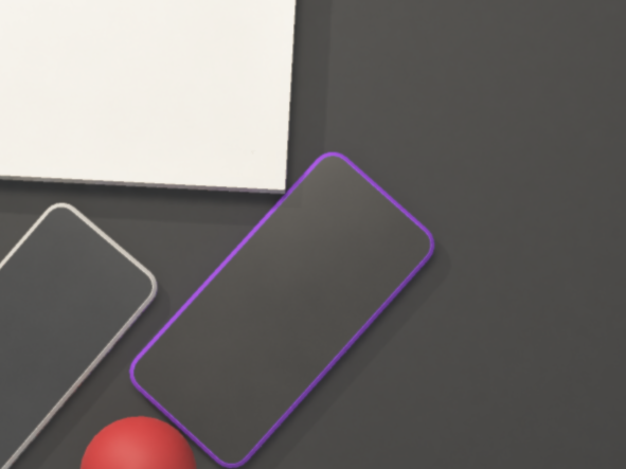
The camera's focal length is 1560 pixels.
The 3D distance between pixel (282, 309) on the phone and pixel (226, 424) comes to 6.4 centimeters.
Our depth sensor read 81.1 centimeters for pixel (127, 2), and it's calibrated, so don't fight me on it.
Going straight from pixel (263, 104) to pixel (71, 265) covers 12.9 centimeters.
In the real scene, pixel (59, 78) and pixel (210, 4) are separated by 8.7 centimeters, point to point.
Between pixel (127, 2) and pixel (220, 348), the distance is 18.7 centimeters.
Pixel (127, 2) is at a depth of 81.1 centimeters.
